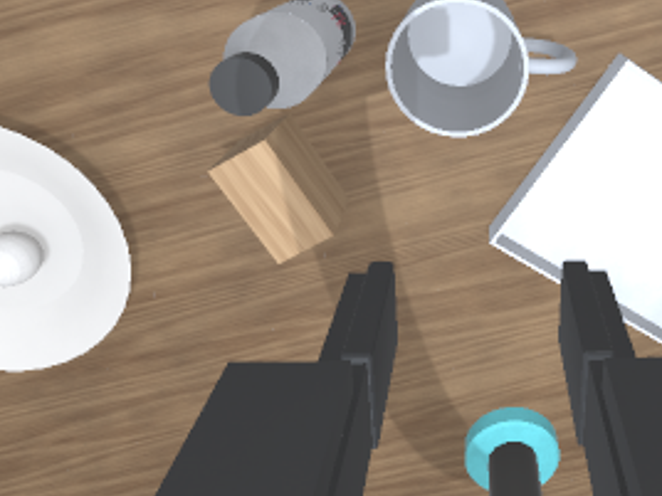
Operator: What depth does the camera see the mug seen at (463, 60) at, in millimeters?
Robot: It's roughly 444 mm from the lens.
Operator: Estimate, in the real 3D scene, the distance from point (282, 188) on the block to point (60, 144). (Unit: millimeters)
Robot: Approximately 198 mm.
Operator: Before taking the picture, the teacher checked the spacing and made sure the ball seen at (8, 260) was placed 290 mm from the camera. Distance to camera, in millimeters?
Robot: Based on your figure, 290 mm.
